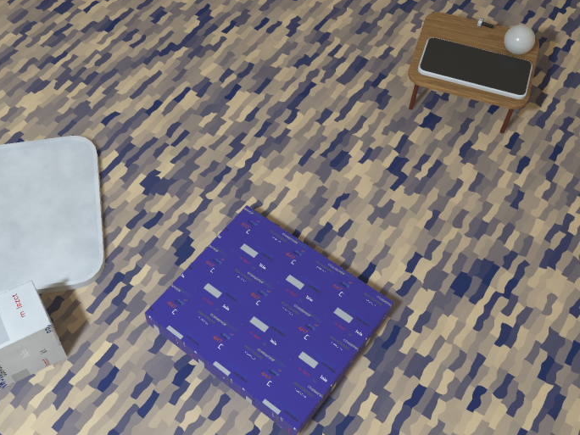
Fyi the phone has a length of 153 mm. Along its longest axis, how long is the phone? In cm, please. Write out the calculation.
True size ≈ 15.3 cm, as given
Answer: 15.3 cm
